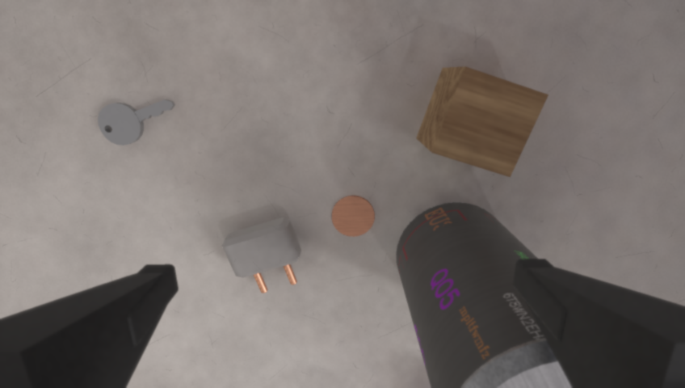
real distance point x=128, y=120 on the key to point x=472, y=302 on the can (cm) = 19
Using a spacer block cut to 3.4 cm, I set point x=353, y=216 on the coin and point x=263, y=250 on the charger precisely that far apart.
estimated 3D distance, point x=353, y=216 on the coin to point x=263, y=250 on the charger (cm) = 3.4
